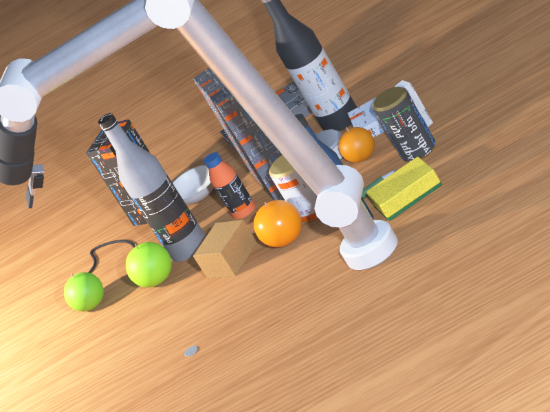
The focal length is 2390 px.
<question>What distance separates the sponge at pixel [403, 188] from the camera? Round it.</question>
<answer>4 m.</answer>
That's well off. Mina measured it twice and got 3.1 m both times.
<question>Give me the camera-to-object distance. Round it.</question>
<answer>3.1 m.</answer>
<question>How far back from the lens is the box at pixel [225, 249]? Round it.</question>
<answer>3.2 m.</answer>
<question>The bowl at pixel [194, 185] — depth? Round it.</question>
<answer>3.4 m.</answer>
